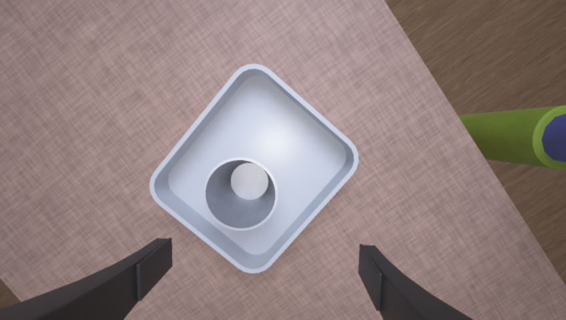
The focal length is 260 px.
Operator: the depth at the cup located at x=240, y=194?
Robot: It's roughly 381 mm from the lens.
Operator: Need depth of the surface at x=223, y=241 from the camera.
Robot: Maybe 374 mm.
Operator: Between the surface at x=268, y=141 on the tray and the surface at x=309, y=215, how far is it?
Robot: About 120 mm apart.
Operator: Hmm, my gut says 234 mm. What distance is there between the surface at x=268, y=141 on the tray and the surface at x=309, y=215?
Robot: About 120 mm apart.
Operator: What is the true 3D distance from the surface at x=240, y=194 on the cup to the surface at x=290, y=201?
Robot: Roughly 75 mm in a straight line.
